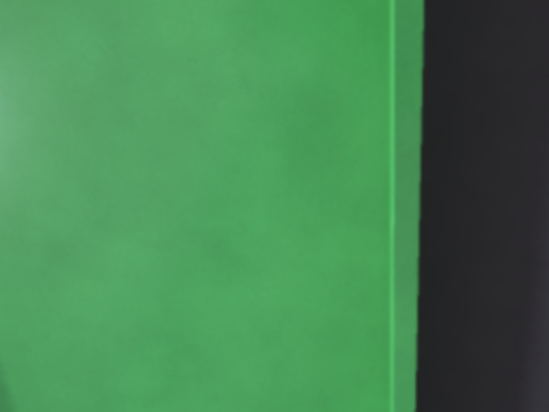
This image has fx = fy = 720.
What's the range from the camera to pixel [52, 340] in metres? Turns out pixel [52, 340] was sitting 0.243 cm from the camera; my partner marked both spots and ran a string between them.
It looks closer to 0.243 meters, so I'd double-check that 0.243 cm.
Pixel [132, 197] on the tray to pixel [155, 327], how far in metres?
About 0.047 meters.
